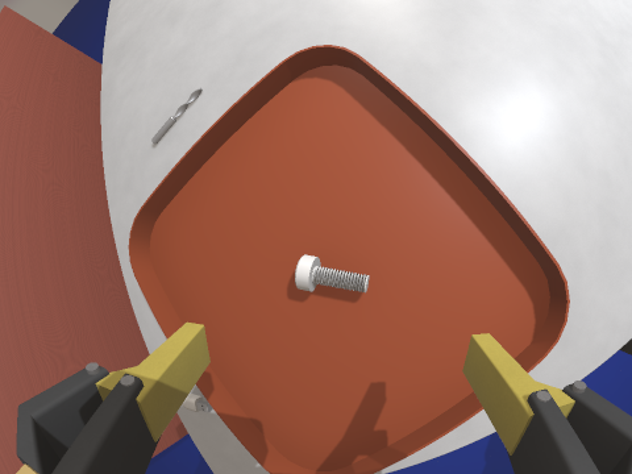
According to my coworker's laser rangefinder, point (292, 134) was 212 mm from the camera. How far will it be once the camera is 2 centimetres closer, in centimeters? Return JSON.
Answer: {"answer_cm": 19.2}
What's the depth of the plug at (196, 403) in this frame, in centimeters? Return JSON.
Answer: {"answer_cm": 21.7}
